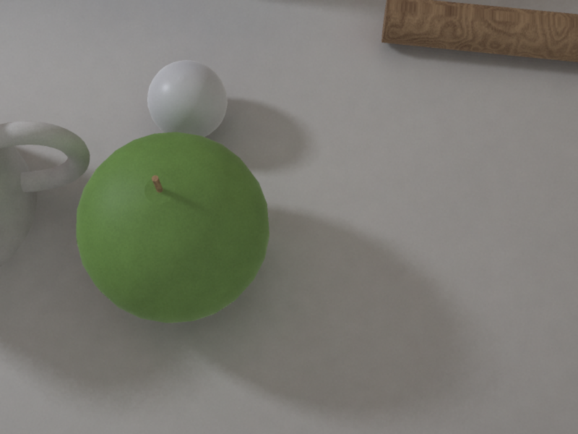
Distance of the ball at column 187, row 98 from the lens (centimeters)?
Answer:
Somewhere near 34.2 cm.
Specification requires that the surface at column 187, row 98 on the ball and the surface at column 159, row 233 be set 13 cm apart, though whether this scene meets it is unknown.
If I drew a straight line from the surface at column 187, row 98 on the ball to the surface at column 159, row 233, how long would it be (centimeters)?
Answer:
I get 9.2 cm.
